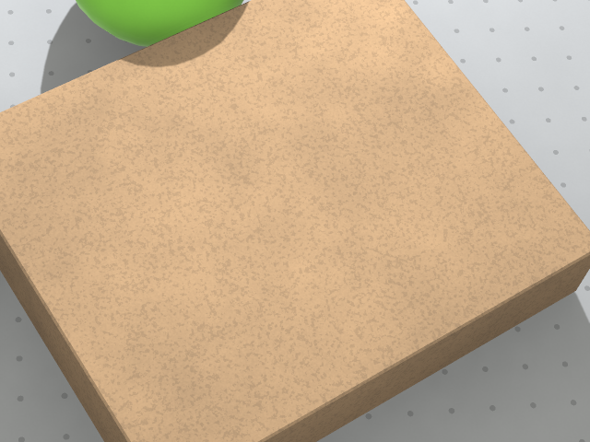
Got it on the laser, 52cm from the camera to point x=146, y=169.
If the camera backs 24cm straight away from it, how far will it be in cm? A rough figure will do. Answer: 76cm
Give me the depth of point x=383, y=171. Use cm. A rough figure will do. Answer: 53cm
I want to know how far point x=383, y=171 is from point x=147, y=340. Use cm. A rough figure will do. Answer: 11cm
